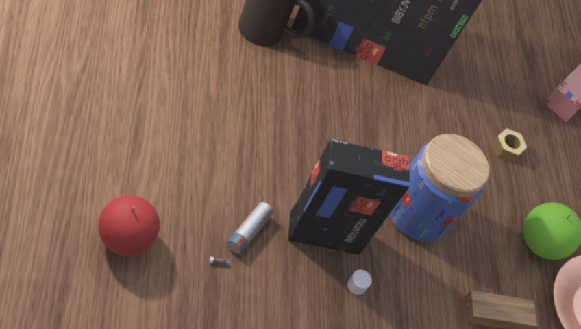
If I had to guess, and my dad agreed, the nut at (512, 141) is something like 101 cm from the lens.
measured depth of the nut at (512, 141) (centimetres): 123
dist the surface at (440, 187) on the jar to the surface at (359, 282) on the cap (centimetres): 15
